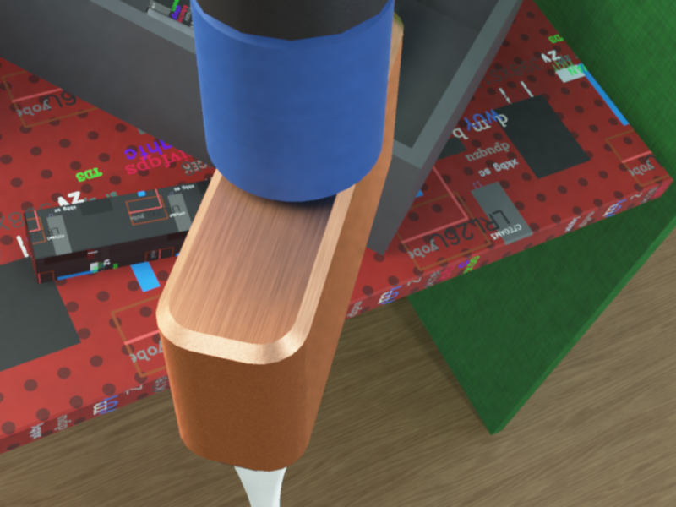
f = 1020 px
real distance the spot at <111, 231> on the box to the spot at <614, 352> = 1.056 m.
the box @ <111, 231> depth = 0.759 m.
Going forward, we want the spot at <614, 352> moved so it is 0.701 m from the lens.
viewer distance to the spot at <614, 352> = 1.608 m.
